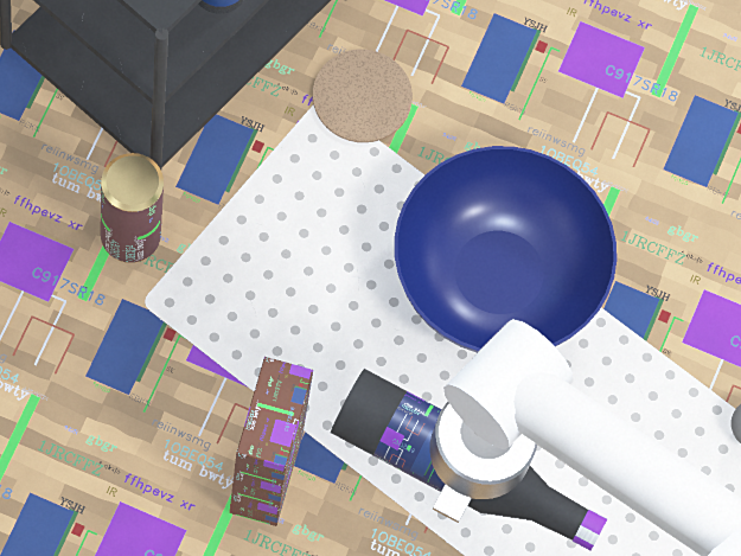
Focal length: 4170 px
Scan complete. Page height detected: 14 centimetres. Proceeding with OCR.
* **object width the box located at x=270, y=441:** 5 centimetres.
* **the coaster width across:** 9 centimetres.
